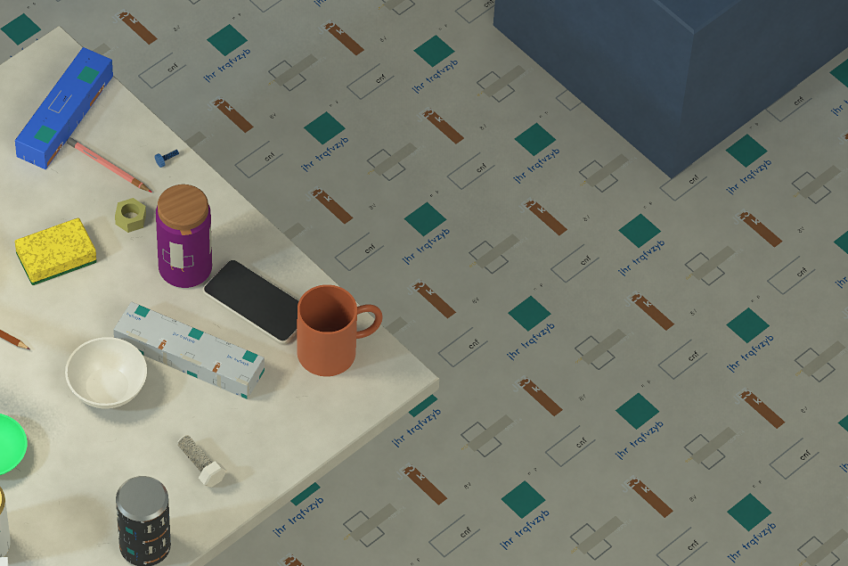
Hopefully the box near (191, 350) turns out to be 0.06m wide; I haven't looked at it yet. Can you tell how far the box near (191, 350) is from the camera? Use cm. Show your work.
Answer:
True span: about 5.8 cm
Opposite edges: (180, 370), (197, 329)
Span in the image = sqrt((197 - 180)^2 + (370 - 329)^2) = 44 px
Focal length: about 3530 px
Distance = focal length * true span / span in the image = 3530 * 5.8 / 44 = 465.3 cm
